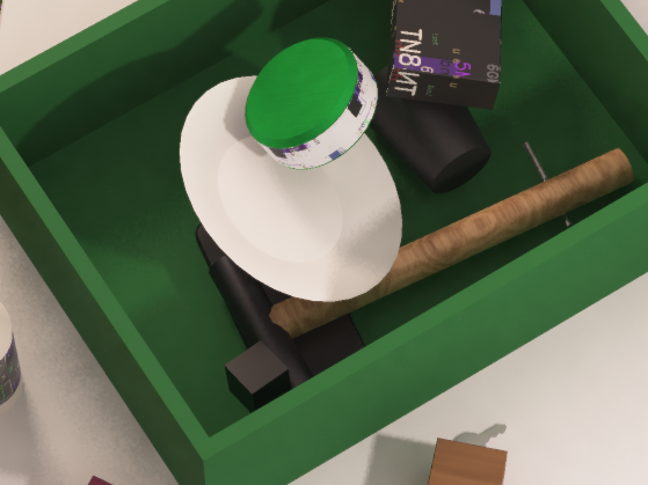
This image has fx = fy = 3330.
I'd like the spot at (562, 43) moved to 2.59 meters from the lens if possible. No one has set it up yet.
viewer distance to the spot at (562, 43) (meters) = 2.28
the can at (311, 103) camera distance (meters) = 2.14
